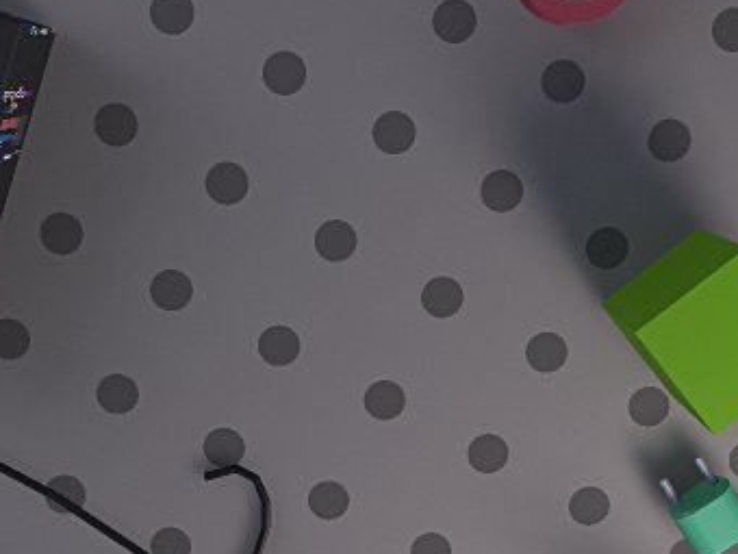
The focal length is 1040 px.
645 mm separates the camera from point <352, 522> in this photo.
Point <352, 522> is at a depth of 645 mm.
